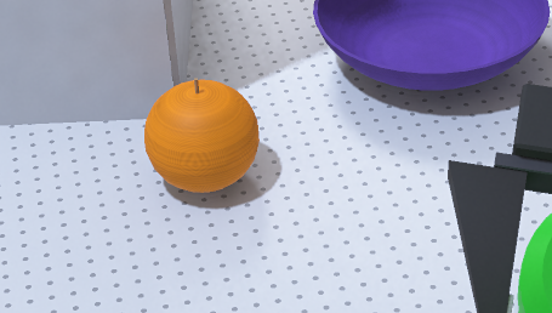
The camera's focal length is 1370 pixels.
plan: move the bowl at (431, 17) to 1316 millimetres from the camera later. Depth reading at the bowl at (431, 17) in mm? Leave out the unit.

1017

